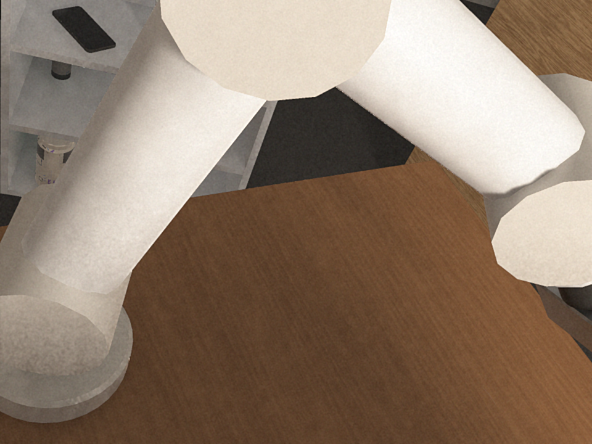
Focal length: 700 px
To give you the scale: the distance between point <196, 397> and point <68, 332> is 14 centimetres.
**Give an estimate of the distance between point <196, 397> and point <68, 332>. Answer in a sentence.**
The 3D distance between point <196, 397> and point <68, 332> comes to 14 centimetres.

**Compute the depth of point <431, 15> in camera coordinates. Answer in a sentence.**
The z-distance from the camera to point <431, 15> is 27.6 centimetres.

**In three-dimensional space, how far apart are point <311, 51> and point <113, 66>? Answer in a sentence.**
Measured point to point, point <311, 51> and point <113, 66> are 90 centimetres apart.

